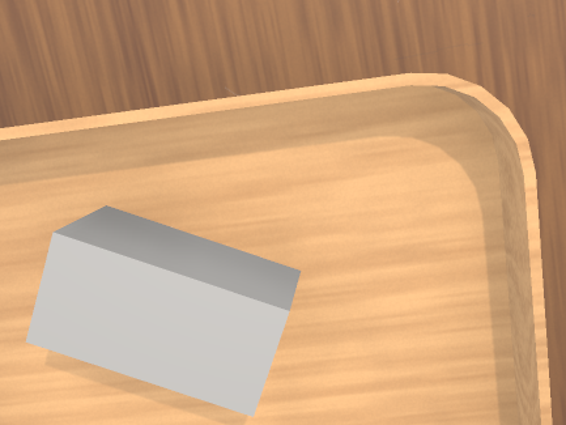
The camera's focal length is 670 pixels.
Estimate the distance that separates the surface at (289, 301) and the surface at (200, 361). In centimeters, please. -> 2.8 centimetres.
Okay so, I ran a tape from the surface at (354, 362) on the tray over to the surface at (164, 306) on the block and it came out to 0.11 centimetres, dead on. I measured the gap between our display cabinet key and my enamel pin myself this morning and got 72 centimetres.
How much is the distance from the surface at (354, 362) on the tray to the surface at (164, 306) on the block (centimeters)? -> I think there's been a mix-up: it looks like 7 centimetres, not 0.11 centimetres.
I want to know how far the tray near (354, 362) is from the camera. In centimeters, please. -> 21.3 centimetres.
